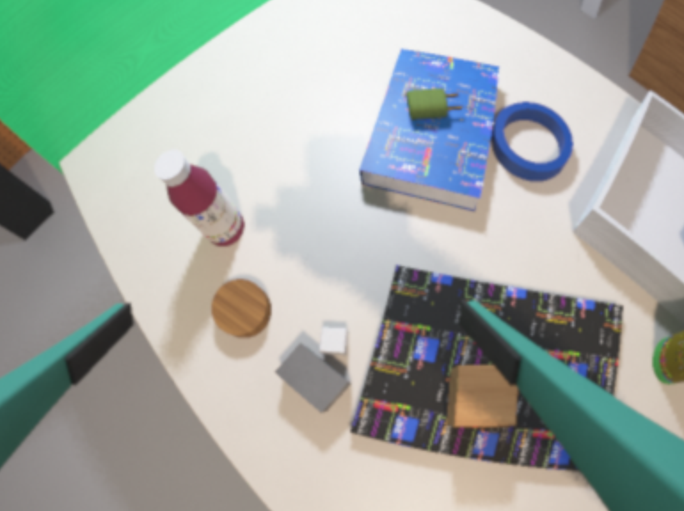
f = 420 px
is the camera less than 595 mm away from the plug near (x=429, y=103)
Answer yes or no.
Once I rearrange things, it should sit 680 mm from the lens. Yes
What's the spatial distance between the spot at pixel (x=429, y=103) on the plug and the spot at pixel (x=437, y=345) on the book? 251 mm
